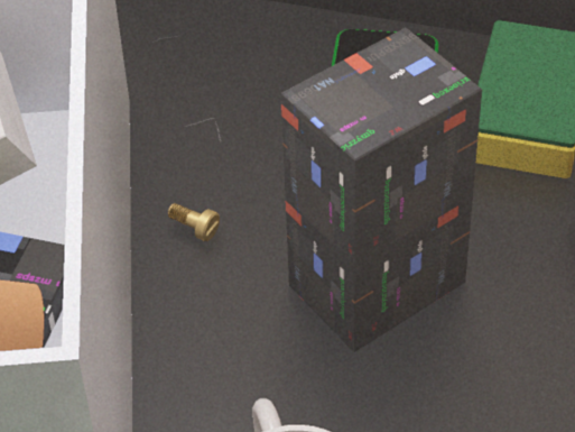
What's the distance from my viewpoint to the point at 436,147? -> 796 millimeters
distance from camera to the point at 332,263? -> 841 millimeters
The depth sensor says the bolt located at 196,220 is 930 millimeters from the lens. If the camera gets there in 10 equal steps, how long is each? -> 93 millimeters
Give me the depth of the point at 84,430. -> 641 millimeters
